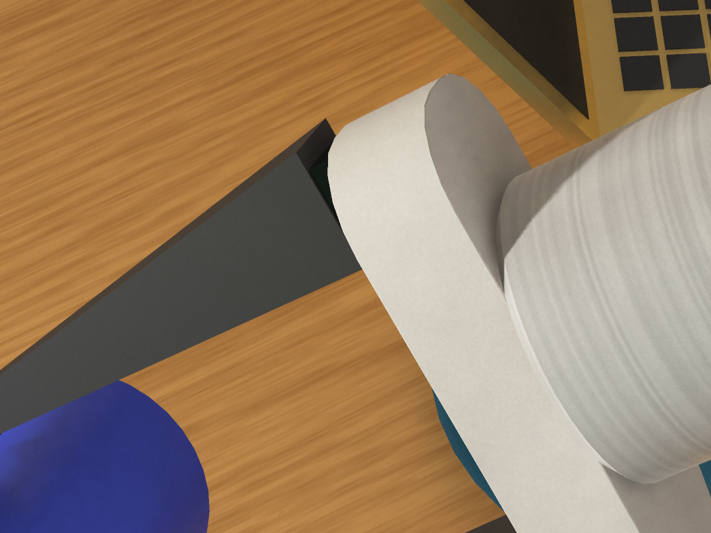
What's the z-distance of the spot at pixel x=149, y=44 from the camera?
1171 mm.
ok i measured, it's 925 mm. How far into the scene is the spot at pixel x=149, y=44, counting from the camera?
925 mm.
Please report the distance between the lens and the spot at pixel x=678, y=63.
914 mm.
